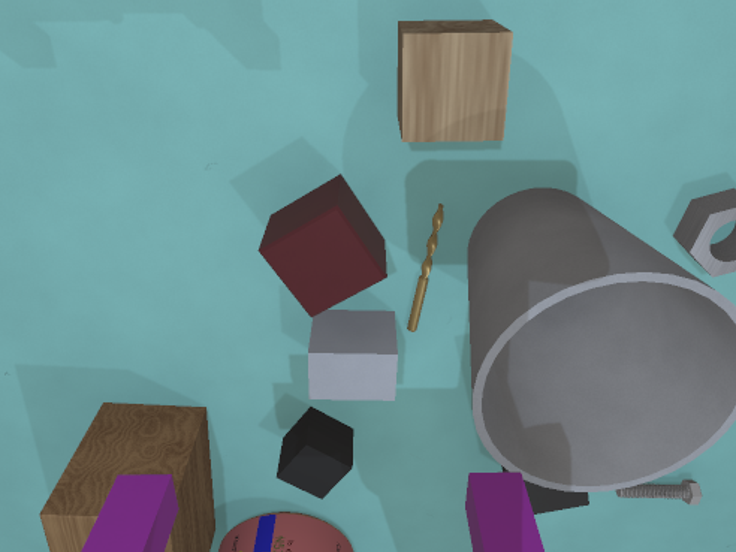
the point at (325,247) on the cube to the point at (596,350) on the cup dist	12.3 cm
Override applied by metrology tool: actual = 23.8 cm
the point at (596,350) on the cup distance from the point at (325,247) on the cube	23.8 cm
